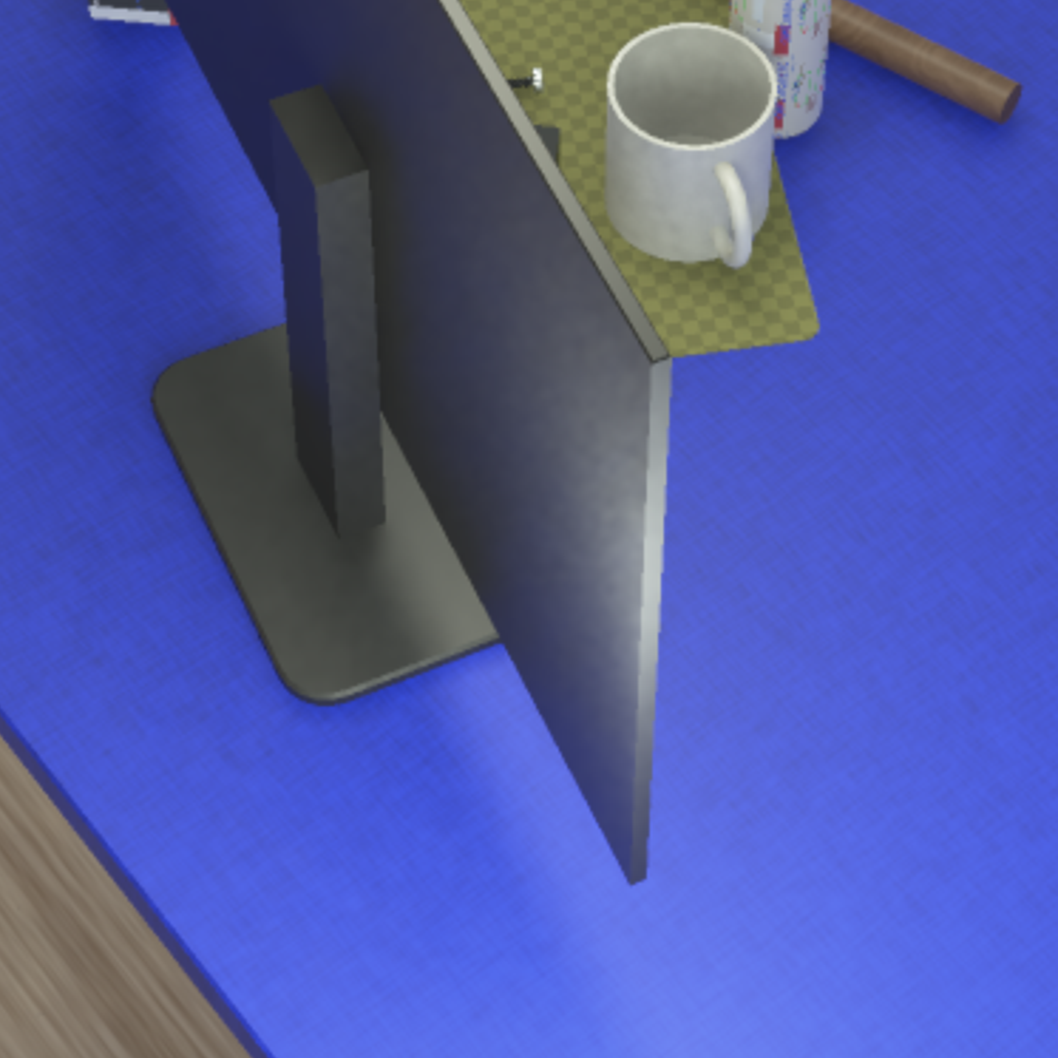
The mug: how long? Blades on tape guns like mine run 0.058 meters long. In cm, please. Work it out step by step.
Depth ≈ 194.7 cm
Opposite edges: (679, 258), (697, 23)
Span in the image = √((697 - 679)² + (258 - 23)²) = 236 px
Focal length ≈ 3710 px
Actual span = depth · span in the image / focal length = 194.7 · 236 / 3710 = 12.4 cm
